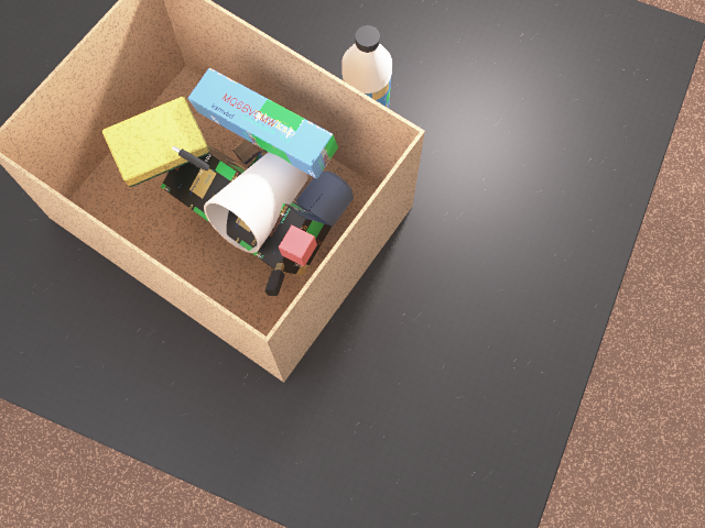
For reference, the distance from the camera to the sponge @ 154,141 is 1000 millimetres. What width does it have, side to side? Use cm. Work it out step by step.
Depth ≈ 100.0 cm (as stated)
Endpoints: (115, 159), (196, 124)
Span in pixels = √((196 − 115)² + (159 − 124)²) = 88 px
Focal length ≈ 850 px
Real span = depth × span in pixels ÷ focal length = 100.0 × 88 ÷ 850 = 10.4 cm
